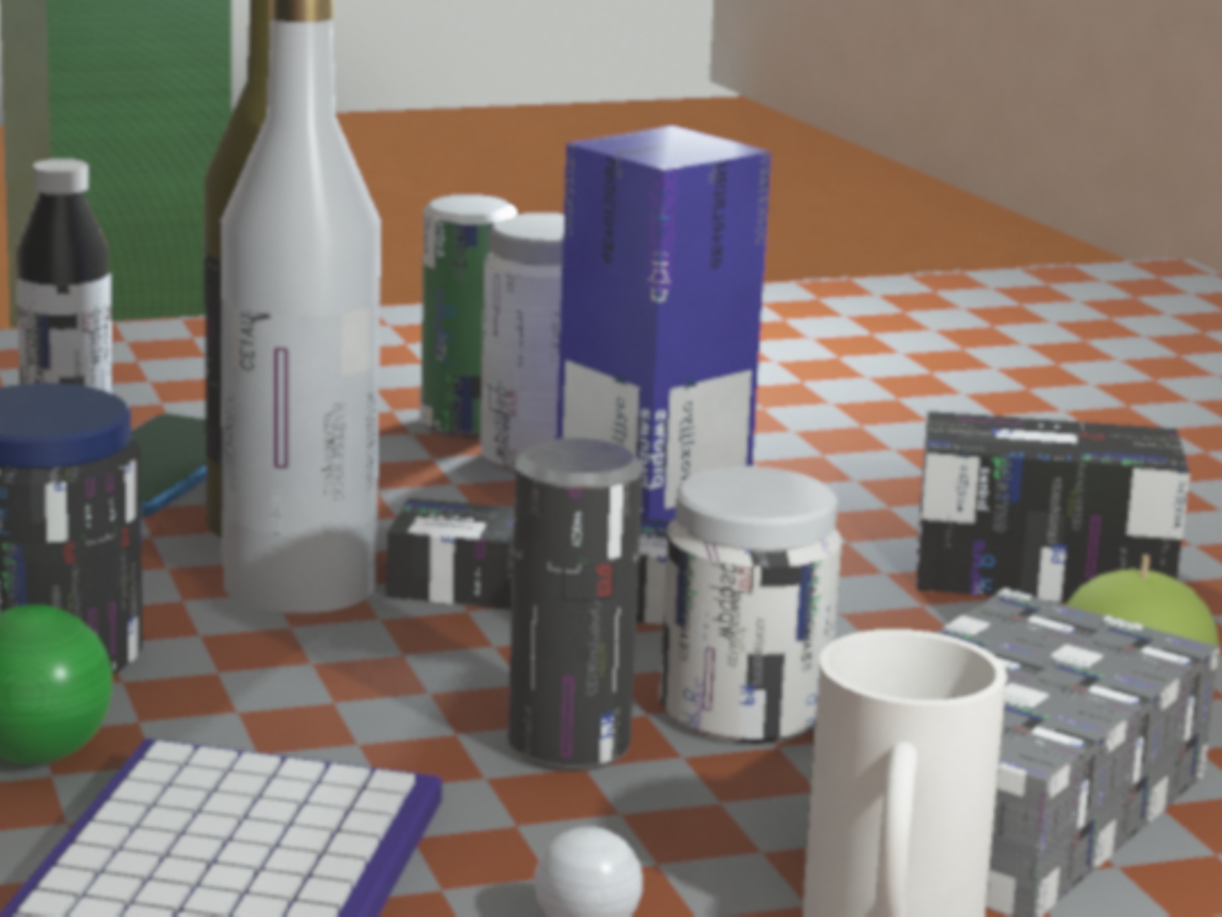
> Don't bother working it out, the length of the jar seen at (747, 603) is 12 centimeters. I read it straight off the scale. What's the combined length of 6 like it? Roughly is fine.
72 centimeters.
